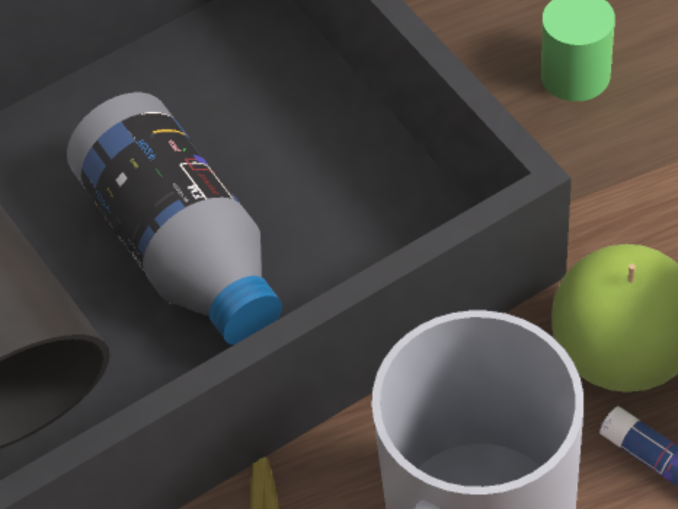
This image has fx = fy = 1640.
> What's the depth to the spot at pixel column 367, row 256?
769 mm
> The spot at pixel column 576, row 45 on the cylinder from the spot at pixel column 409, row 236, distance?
121 mm
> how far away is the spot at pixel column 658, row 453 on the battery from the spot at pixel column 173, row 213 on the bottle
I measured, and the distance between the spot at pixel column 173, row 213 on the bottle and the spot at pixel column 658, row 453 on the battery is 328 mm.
328 mm
